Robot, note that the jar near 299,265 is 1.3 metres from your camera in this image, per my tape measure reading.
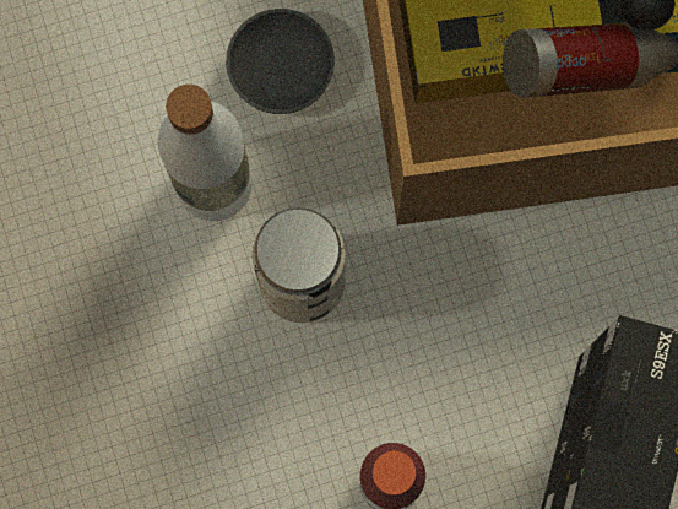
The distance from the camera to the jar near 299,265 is 1.3 metres.
